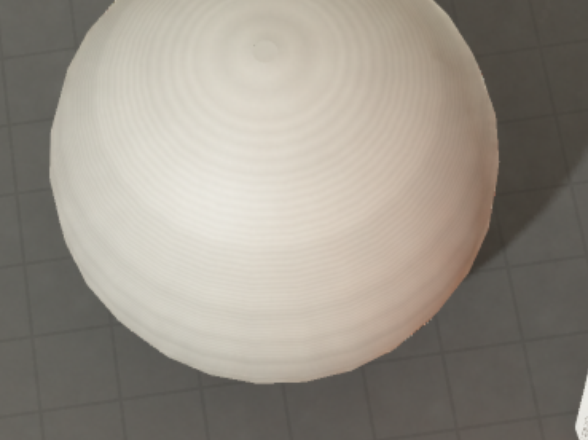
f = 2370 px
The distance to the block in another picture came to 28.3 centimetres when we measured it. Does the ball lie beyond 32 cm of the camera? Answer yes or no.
No
